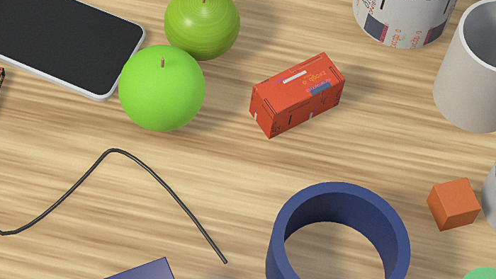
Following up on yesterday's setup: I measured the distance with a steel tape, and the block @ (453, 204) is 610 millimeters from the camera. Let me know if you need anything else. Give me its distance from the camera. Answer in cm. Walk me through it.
Depth = 61.0 cm, as given
No estimate is needed, so the answer is 61.0 cm.
